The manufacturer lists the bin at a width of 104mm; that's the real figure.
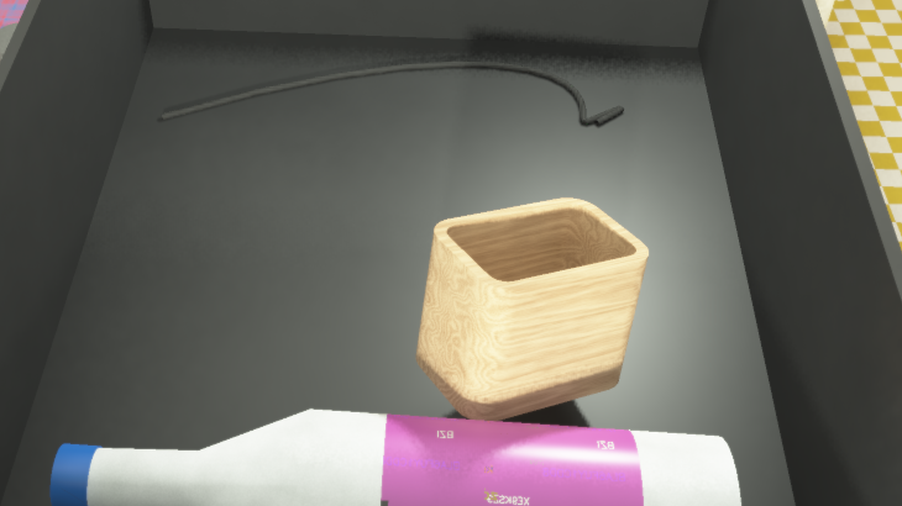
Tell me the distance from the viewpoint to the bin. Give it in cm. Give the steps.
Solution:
Actual span = 10.4 cm (your figure)
Edge pixels: (425, 294), (631, 324)
Span in pixels = √((631 - 425)² + (324 - 294)²) = 208 px
Focal length ≈ 1180 px
Distance from the camera = focal length · actual span / span in pixels = 1180 · 10.4 / 208 = 59.0 cm
